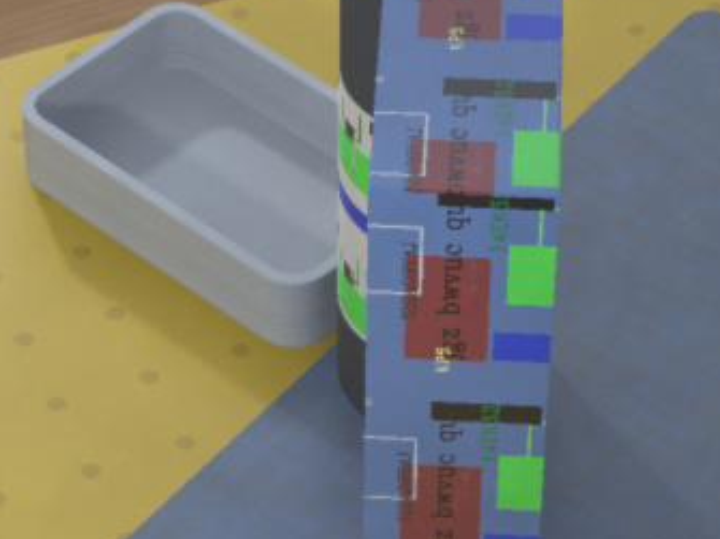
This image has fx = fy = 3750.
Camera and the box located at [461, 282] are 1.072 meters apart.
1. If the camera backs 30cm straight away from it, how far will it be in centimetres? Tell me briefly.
Going by the figure you gave, it's 137.2cm.
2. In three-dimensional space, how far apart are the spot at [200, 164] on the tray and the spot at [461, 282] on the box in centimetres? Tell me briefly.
Straight line: 43.5cm.
